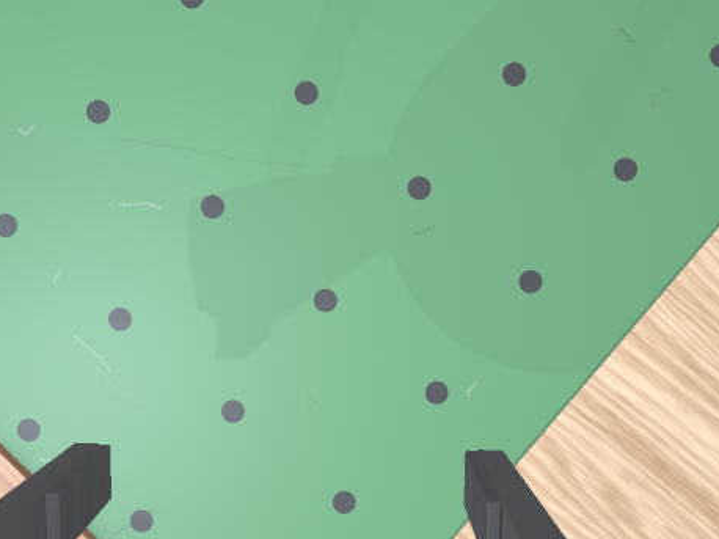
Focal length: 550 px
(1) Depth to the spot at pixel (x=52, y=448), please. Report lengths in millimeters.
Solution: 155
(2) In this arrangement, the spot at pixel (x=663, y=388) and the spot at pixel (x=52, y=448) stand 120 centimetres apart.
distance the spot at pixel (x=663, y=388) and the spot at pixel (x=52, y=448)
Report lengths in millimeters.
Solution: 1200
